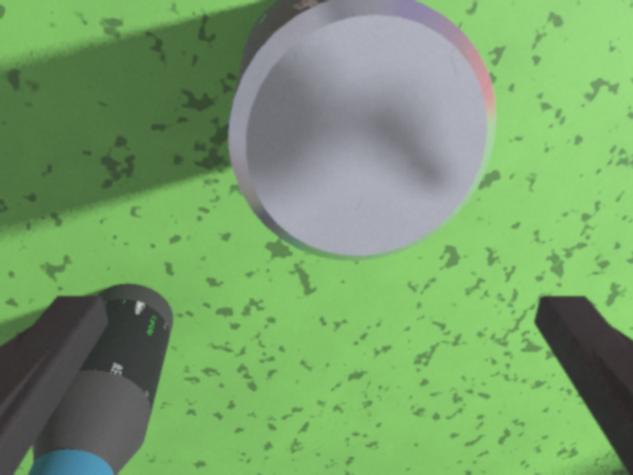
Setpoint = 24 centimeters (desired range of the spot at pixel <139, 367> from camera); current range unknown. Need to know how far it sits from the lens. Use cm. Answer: 21.8
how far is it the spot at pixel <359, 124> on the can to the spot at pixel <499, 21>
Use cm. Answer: 15.1
